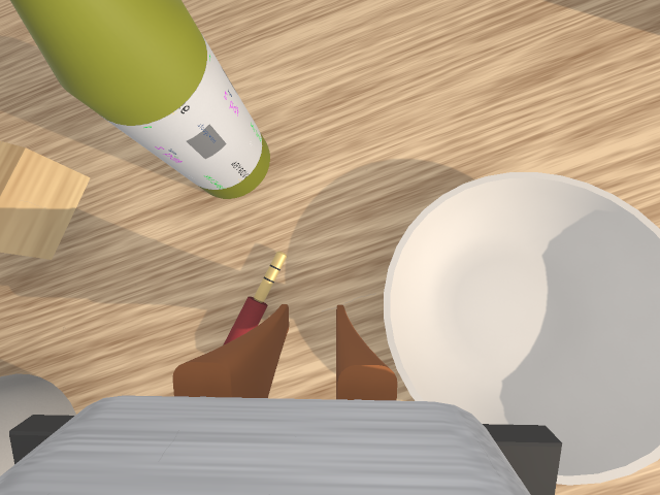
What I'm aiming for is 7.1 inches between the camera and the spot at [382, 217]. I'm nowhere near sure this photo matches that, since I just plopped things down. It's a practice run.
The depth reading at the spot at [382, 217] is 6.4 inches.
